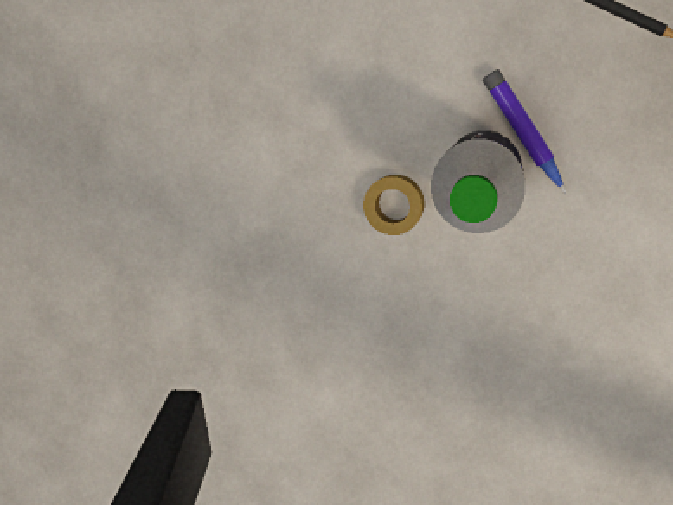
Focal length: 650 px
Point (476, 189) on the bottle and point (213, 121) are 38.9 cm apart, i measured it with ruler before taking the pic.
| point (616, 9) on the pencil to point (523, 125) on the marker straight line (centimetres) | 14.6 |
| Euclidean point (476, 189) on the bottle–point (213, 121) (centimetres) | 38.9 |
